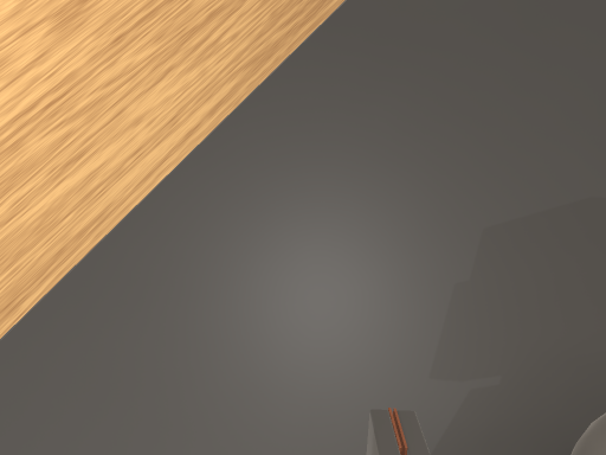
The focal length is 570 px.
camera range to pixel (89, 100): 64.4 cm.
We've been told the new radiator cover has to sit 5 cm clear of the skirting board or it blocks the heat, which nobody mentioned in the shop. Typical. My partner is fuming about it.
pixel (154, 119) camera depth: 75.9 cm.
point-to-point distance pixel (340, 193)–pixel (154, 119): 57.1 cm.
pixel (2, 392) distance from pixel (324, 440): 11.8 cm.
